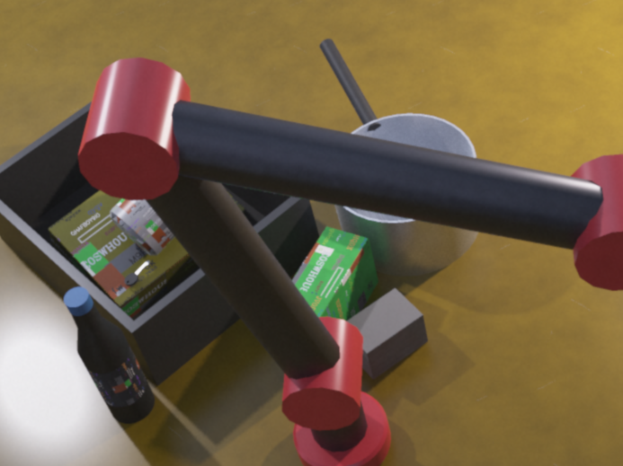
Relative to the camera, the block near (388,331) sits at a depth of 154.8 cm.
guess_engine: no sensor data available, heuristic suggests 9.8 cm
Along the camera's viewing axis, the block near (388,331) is 154.8 cm out.
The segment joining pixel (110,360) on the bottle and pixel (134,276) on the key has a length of 18.6 cm.
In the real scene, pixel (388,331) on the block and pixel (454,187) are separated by 45.7 cm, point to point.
